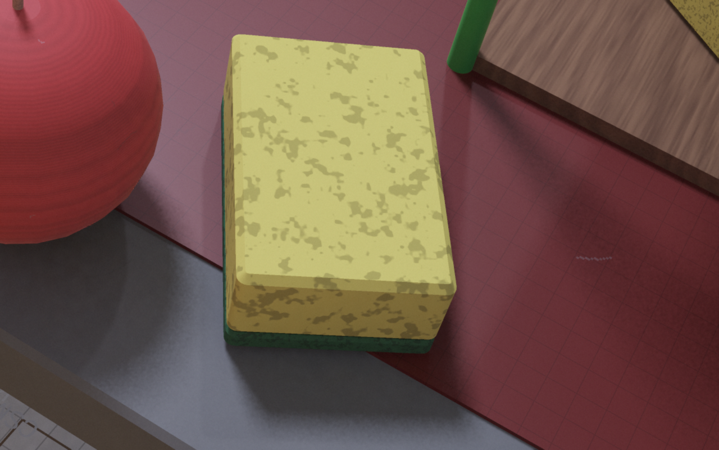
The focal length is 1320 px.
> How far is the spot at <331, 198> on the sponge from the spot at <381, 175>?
approx. 0.6 in
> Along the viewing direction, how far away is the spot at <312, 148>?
approx. 13.6 in
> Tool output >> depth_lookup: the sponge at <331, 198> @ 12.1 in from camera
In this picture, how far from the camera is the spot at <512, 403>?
approx. 12.4 in
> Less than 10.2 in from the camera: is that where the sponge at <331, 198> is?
nope
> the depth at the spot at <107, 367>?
approx. 11.9 in
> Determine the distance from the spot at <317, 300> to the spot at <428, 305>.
approx. 1 in
